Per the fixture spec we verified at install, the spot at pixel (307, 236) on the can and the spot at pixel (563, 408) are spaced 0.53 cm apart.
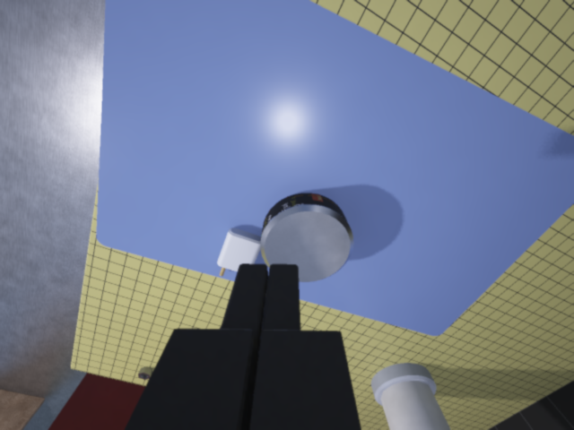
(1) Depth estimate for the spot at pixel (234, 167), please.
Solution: 0.22 meters
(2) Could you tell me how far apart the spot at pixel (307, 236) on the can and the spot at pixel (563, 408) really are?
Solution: About 0.531 meters, going by the photo. Is 0.53 cm a typo?
